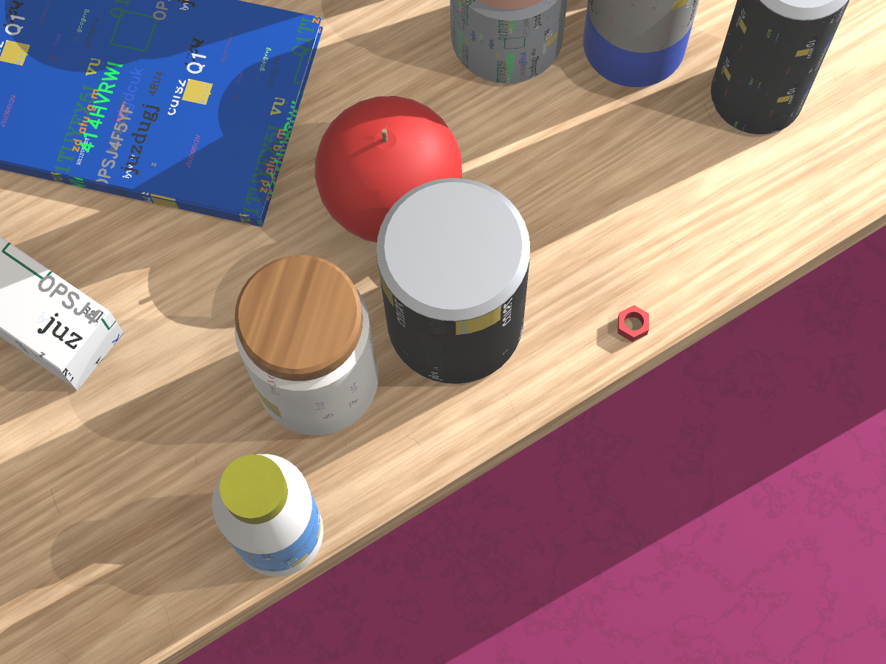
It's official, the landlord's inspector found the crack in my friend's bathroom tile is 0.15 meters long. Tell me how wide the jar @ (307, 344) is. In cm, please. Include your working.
Distance ≈ 74.4 cm
Endpoints: (245, 365), (369, 324)
Apparent span = √((369 − 245)² + (365 − 324)²) = 131 px
Focal length ≈ 1540 px
Real span = distance × apparent span ÷ focal length = 74.4 × 131 ÷ 1540 = 6.3 cm
